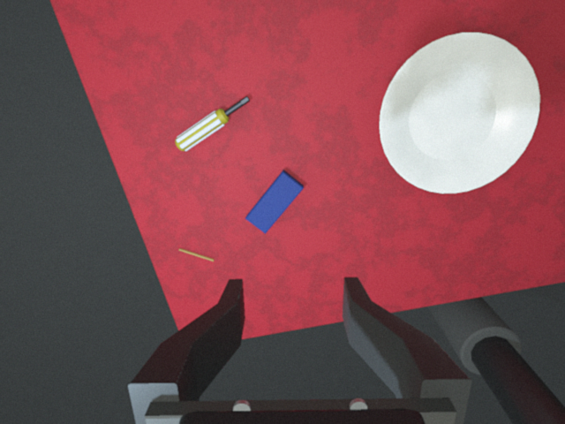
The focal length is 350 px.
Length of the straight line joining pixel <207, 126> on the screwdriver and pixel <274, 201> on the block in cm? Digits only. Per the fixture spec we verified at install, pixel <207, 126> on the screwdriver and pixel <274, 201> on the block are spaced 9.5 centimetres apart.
9.5
